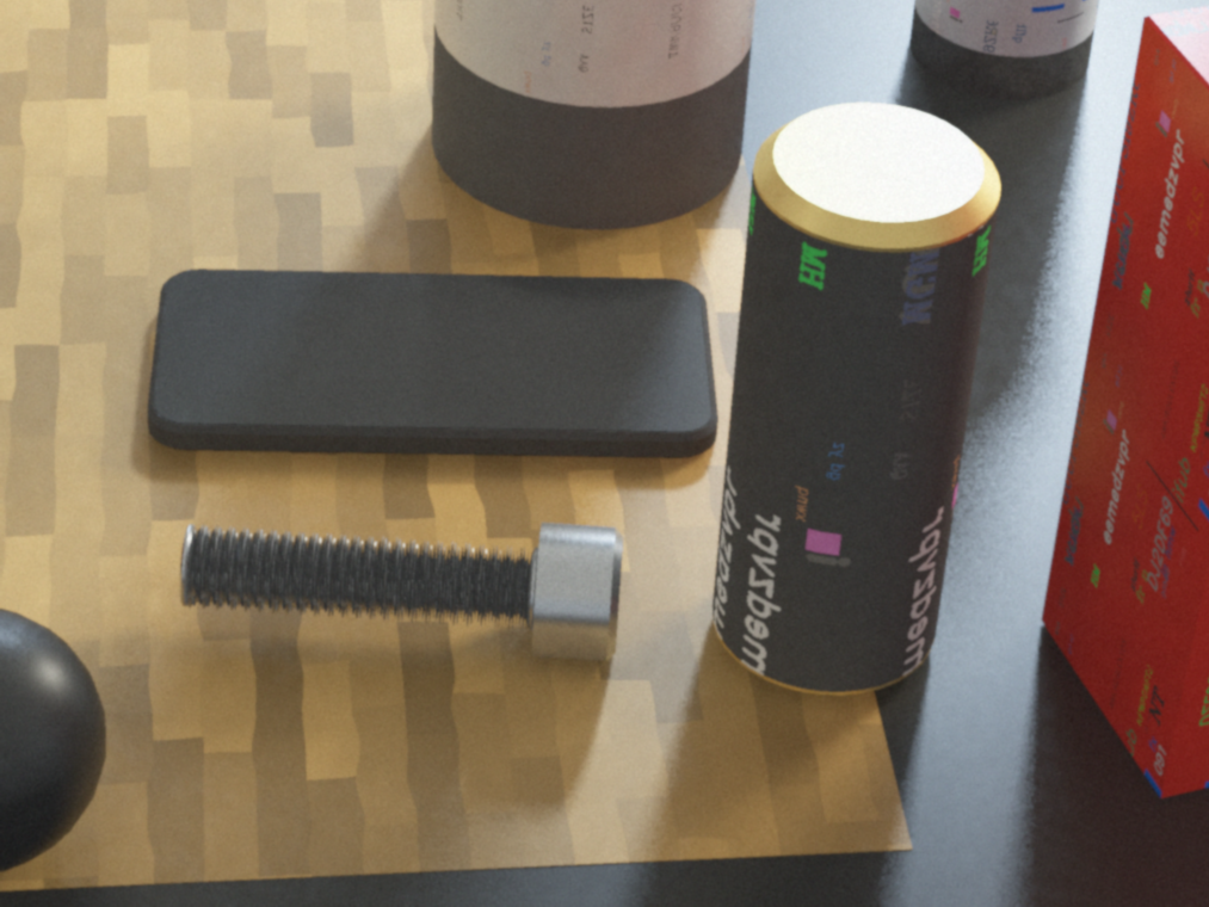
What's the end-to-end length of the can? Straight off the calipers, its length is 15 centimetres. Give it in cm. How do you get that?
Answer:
Real span ≈ 15.0 cm (as stated)
So the length is 15.0 cm.
